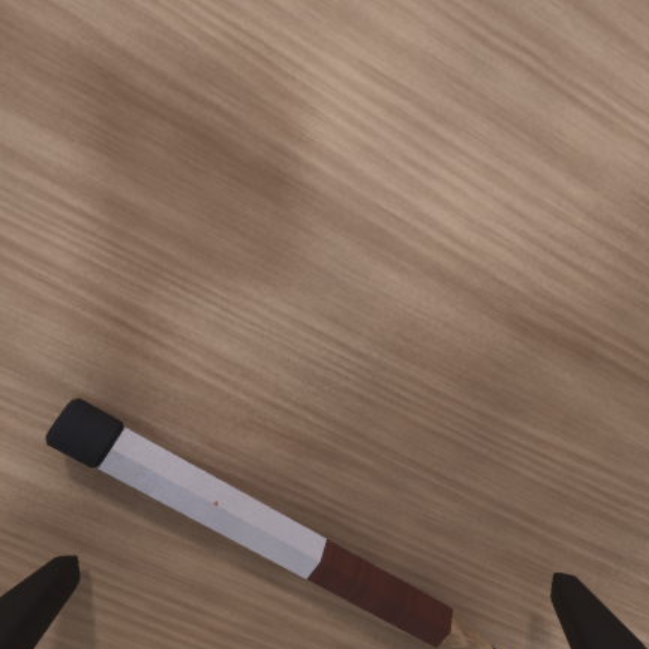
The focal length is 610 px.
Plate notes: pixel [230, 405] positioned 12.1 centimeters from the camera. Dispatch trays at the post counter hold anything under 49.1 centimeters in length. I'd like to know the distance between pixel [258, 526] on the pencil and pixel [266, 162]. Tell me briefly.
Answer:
6.8 centimeters
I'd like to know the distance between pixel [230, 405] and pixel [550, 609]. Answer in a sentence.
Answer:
I get 8.7 centimeters.
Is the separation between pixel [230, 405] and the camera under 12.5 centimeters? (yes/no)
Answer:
Yes
